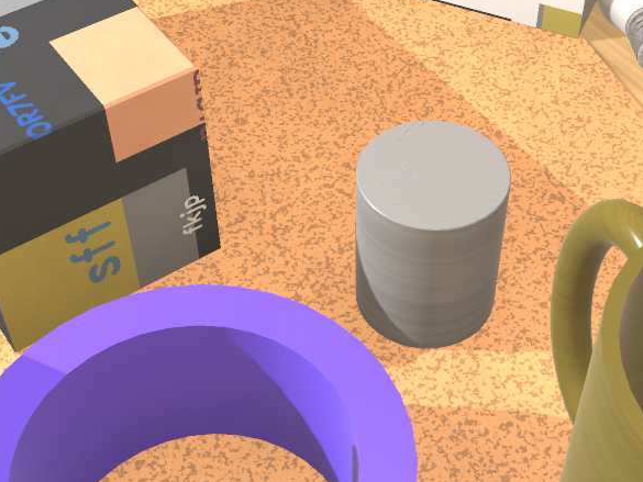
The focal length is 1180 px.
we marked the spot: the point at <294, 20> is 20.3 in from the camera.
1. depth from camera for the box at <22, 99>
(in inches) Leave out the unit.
14
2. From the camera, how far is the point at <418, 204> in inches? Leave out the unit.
14.1
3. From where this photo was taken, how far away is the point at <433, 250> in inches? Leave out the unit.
14.1
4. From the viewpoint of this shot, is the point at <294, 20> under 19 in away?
No
